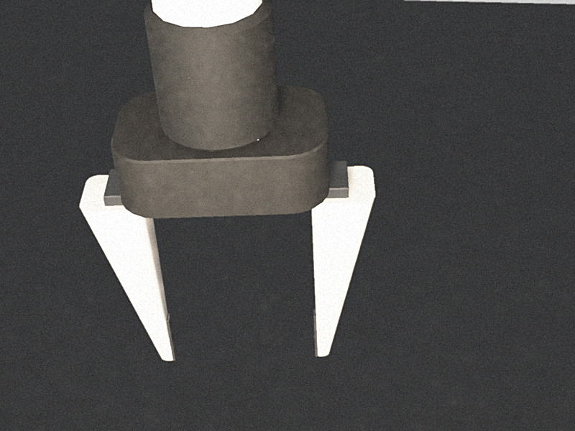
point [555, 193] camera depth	289 centimetres
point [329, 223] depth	46.2 centimetres
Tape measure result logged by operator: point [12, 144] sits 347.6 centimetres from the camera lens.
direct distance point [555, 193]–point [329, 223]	275.4 centimetres
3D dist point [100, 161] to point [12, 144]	36.3 centimetres
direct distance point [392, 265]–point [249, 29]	236.6 centimetres
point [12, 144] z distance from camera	347.6 centimetres
